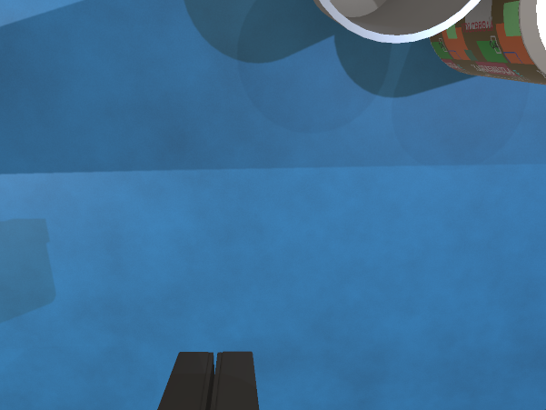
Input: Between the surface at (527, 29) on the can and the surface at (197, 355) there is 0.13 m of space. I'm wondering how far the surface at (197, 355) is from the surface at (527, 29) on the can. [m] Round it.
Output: 0.13
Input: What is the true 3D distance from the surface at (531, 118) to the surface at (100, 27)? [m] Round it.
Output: 0.21
